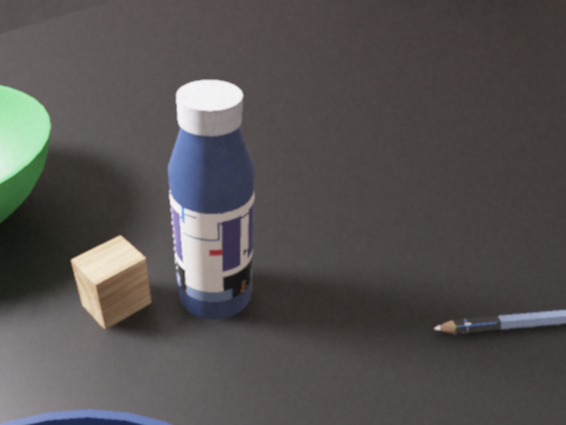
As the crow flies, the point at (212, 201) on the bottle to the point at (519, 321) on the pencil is 0.193 m.
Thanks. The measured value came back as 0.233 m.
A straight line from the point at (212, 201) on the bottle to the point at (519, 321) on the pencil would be 0.233 m long.
